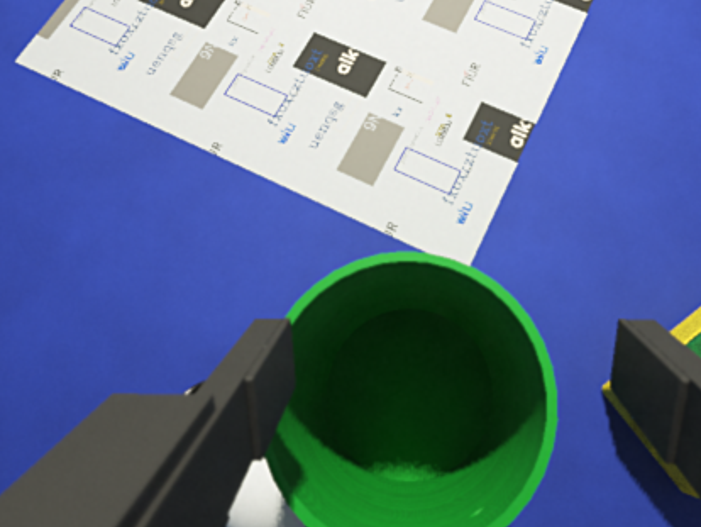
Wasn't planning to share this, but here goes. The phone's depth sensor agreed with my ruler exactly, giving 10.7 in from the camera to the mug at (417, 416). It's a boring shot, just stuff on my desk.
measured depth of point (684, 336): 9.3 in
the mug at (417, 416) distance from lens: 10.7 in
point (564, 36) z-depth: 12.8 in
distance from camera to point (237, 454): 4.3 in
